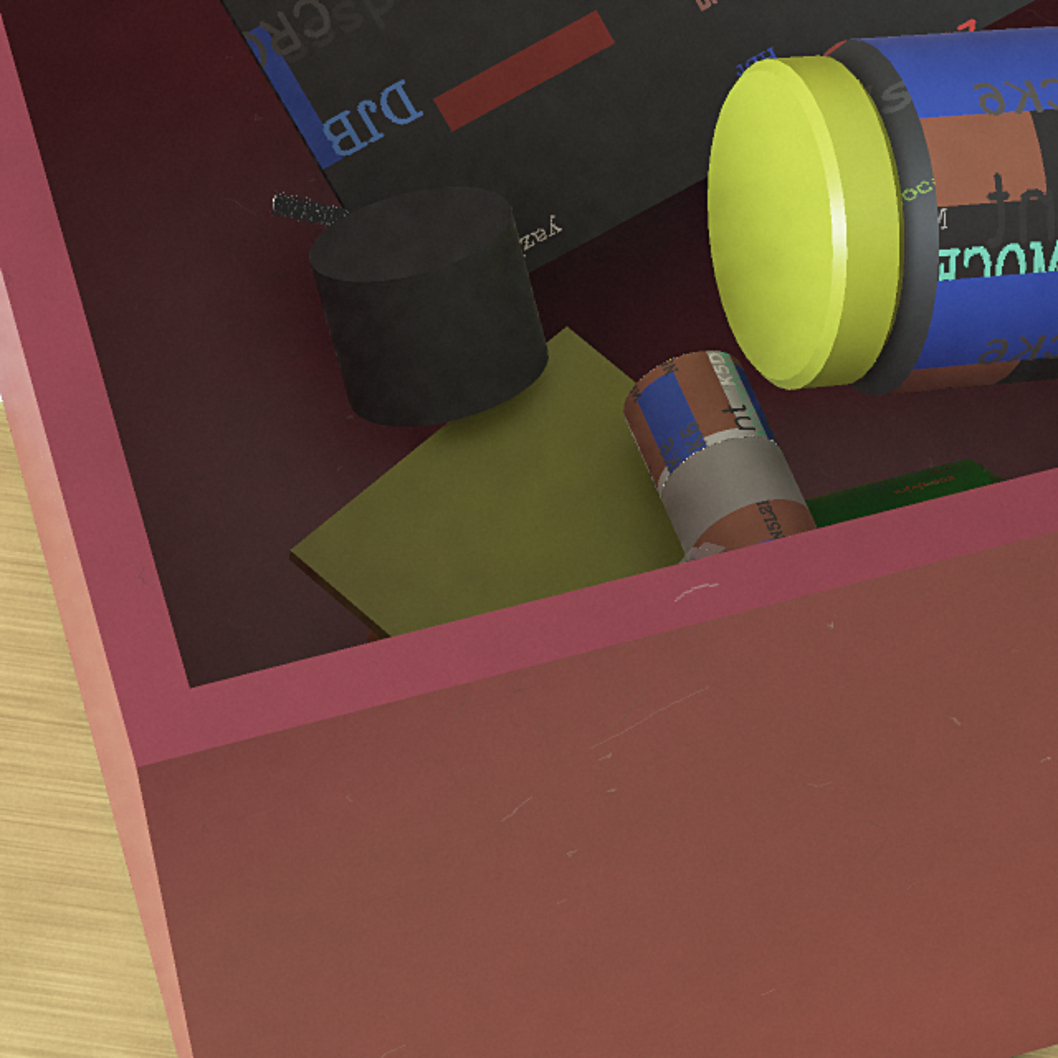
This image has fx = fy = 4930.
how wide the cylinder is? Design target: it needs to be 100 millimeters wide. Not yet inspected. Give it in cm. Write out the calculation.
Depth ≈ 99.6 cm
Edge pixels: (331, 334), (527, 279)
Apparent size = √((527 − 331)² + (334 − 279)²) = 204 px
True size = depth × apparent size ÷ focal length = 99.6 × 204 ÷ 4930 = 4.1 cm
